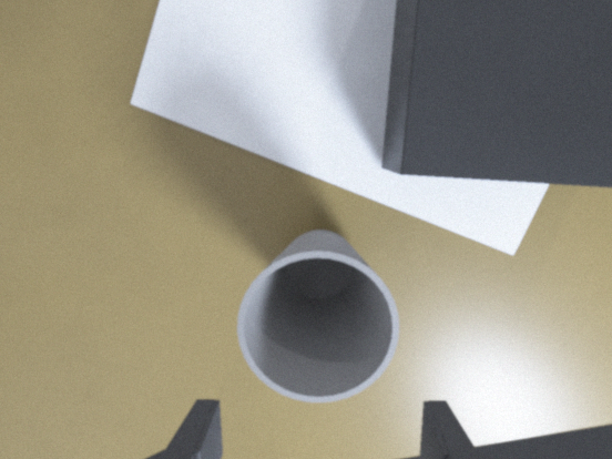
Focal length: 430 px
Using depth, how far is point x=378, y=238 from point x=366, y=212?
0.02 m

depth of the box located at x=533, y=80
0.202 m

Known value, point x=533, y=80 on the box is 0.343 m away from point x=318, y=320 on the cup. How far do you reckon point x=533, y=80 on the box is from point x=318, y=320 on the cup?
0.343 m

